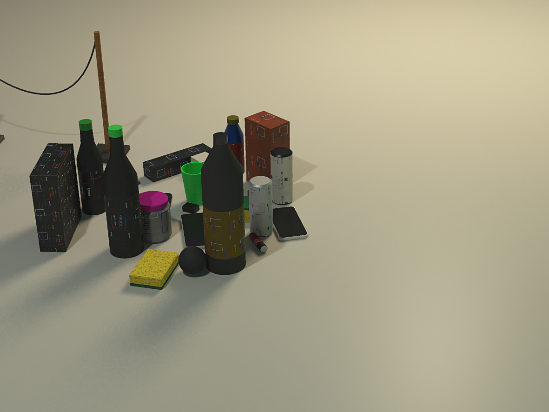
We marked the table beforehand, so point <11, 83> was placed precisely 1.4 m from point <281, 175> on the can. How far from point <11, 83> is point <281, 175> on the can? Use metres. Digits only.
1.4
